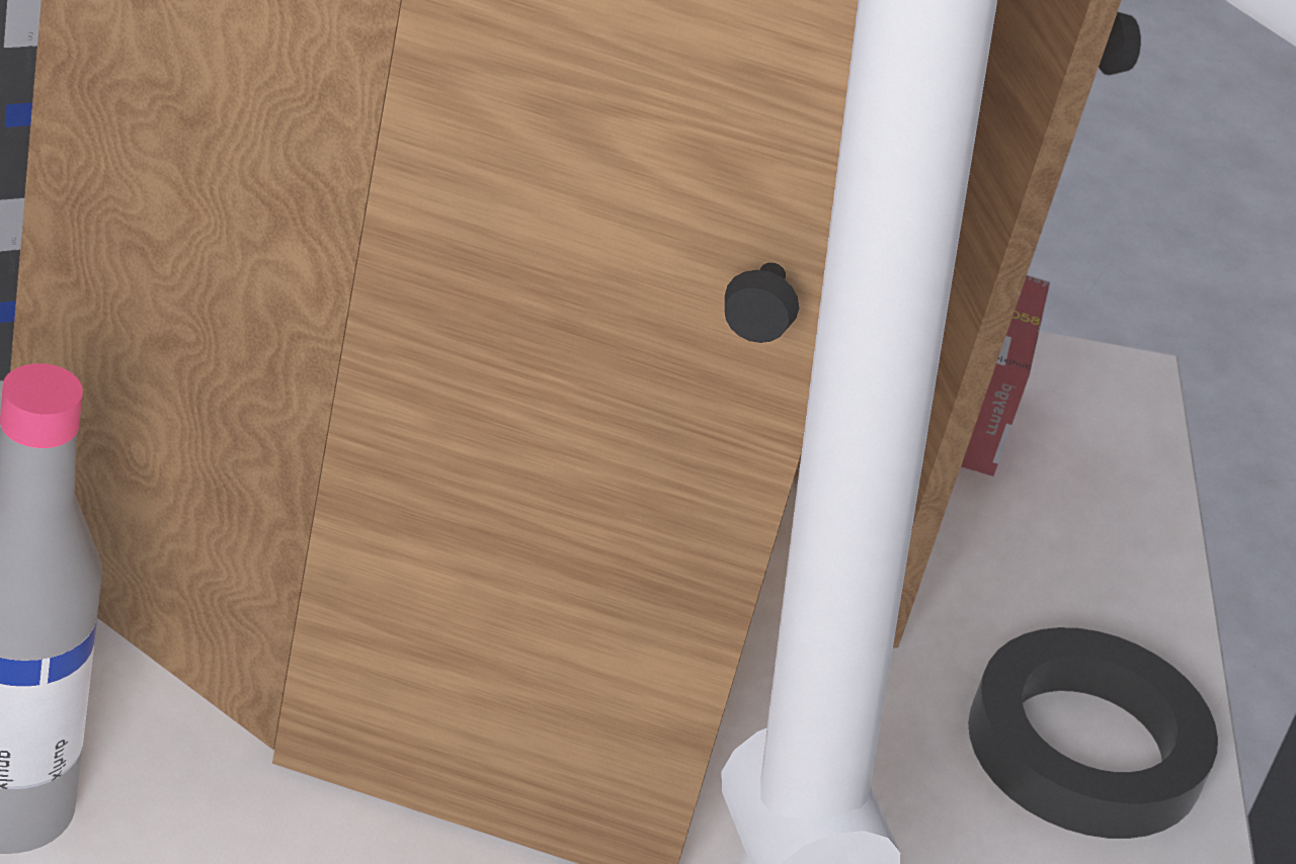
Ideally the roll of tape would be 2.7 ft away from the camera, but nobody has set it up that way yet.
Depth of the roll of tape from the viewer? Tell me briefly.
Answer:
4.7 ft from the camera.
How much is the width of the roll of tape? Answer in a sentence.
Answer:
That'd be about 0.4 ft.
